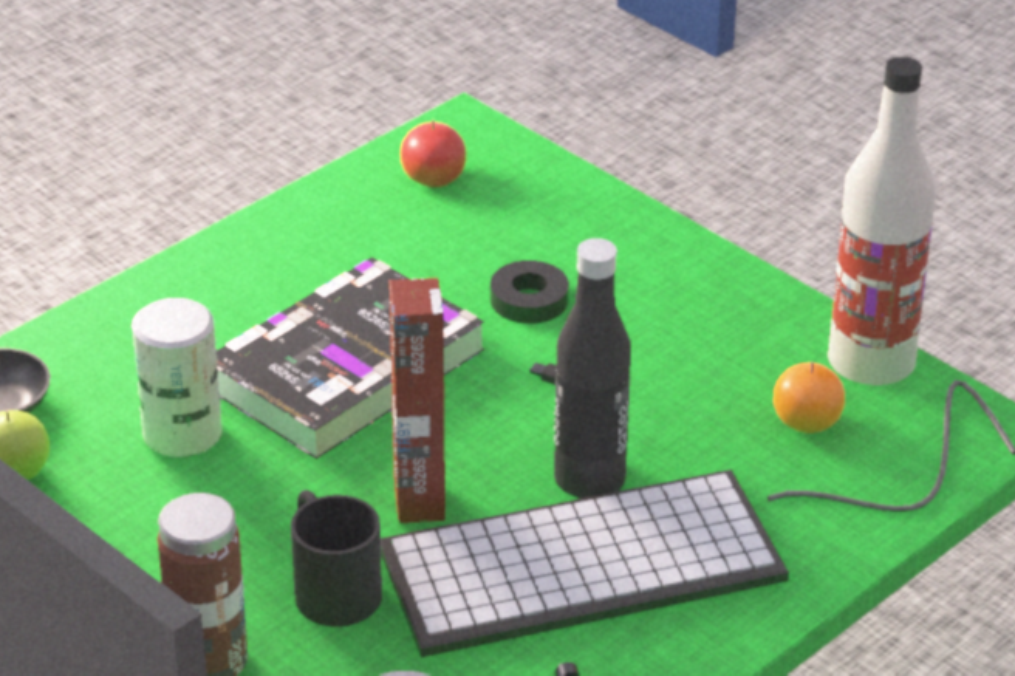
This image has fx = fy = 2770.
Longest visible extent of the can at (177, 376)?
13 cm
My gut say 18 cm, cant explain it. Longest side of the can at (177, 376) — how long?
13 cm
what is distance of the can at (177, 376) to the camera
224 cm
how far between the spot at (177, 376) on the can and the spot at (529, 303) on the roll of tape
35 cm
